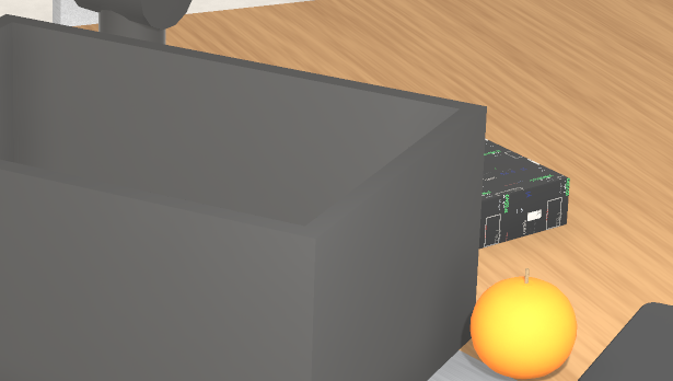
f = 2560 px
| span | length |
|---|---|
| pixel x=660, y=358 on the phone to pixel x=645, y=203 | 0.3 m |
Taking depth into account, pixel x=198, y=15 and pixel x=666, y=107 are 0.5 m apart.
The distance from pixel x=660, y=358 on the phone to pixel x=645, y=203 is 0.3 m.
